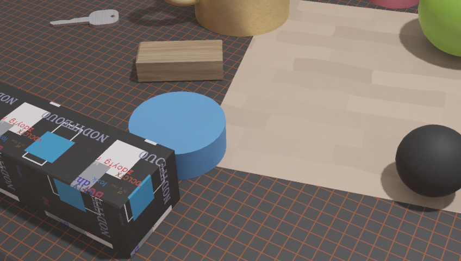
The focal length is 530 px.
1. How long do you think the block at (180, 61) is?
about 0.061 meters
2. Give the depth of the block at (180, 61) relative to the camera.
about 0.37 meters
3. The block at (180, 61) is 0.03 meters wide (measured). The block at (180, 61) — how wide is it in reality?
0.03 meters
